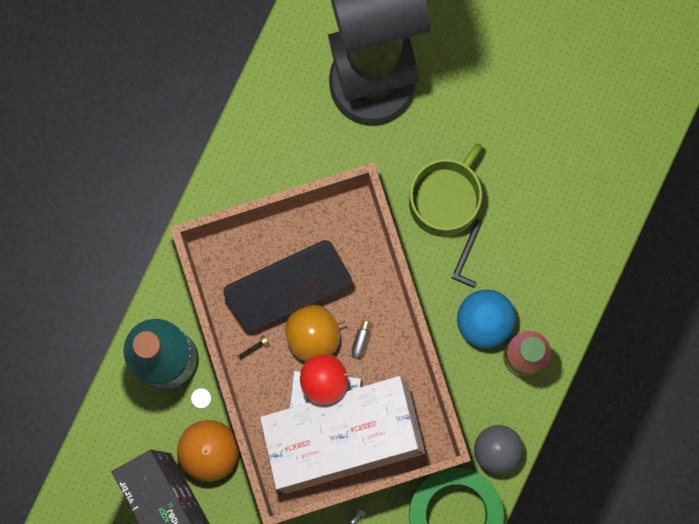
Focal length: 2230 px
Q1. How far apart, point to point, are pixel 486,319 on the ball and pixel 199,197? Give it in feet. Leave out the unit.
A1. 1.3

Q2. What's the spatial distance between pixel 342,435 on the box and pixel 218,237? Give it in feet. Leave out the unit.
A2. 1

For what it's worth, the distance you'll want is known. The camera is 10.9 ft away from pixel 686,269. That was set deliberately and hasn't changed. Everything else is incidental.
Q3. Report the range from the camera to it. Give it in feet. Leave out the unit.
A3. 10.9

